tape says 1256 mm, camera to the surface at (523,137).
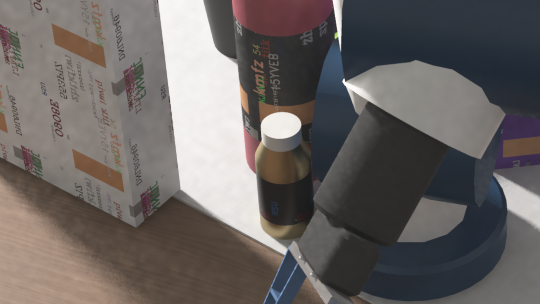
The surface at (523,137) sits 1256 mm from the camera.
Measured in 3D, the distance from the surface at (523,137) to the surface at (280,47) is 172 mm.
